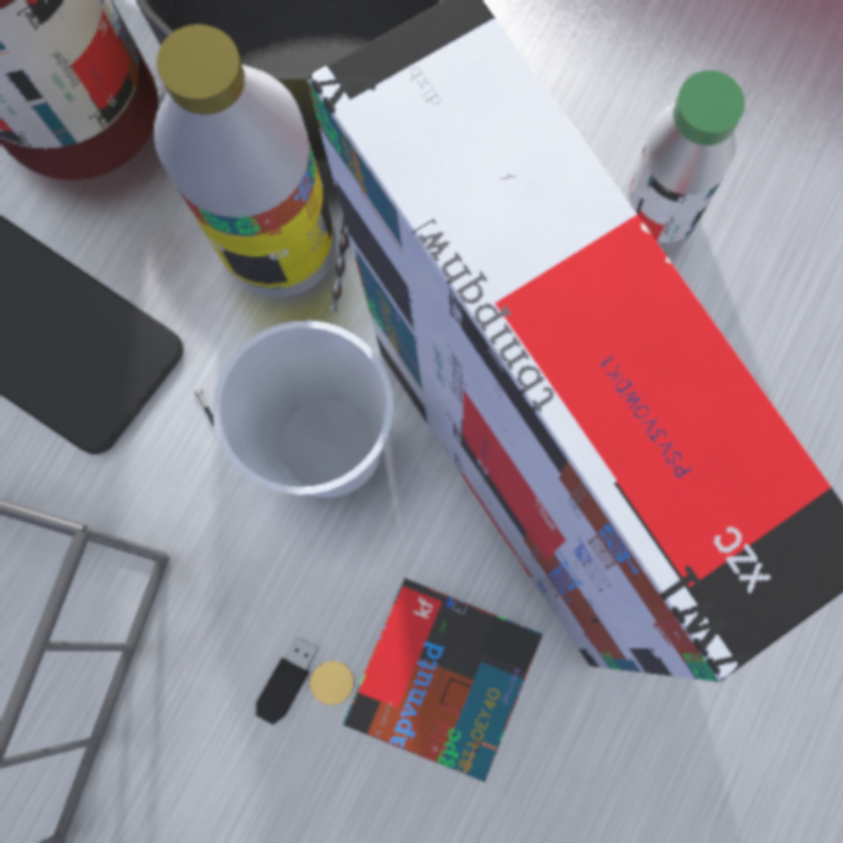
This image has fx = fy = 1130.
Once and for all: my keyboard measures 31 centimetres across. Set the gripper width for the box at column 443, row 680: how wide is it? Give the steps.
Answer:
Distance from the camera ≈ 49.4 cm
Endpoints: (375, 652), (514, 708)
Apparent size = √((514 - 375)² + (708 - 652)²) = 150 px
True size = distance from the camera × apparent size / focal length = 49.4 × 150 / 1130 = 6.6 cm
